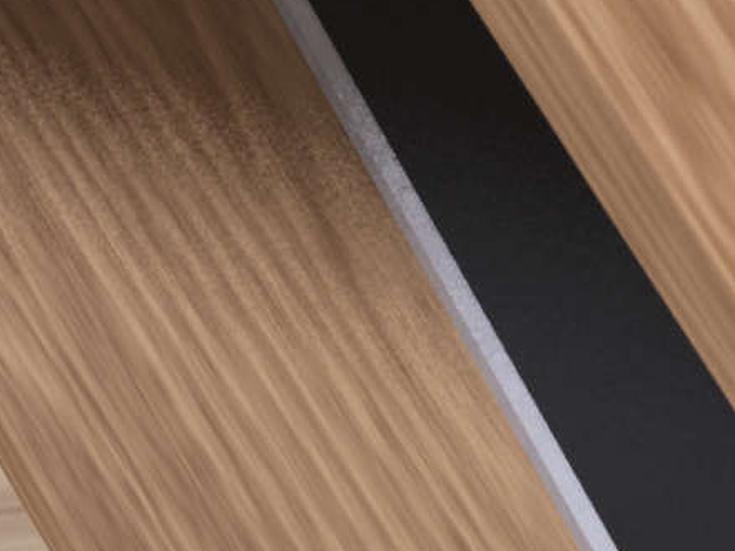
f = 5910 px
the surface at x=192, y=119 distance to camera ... 689 millimeters
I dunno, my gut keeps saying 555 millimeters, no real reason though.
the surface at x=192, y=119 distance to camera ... 689 millimeters
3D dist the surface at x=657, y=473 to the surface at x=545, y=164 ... 41 millimeters
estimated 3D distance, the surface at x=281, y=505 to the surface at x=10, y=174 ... 53 millimeters
